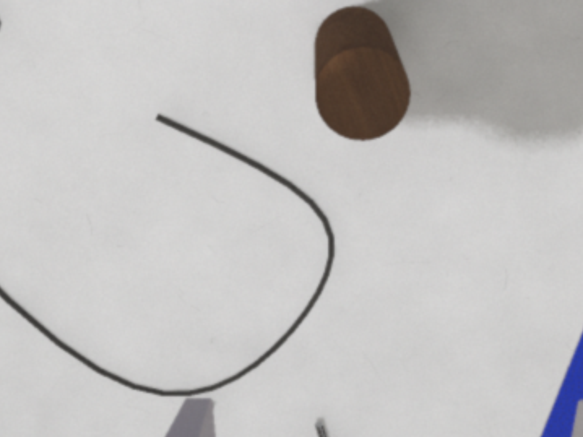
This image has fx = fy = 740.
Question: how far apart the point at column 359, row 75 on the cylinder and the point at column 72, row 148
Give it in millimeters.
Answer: 163 mm

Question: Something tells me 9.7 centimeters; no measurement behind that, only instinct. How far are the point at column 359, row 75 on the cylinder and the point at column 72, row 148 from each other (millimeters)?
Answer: 163 mm

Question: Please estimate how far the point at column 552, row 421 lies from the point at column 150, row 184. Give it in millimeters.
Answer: 1300 mm

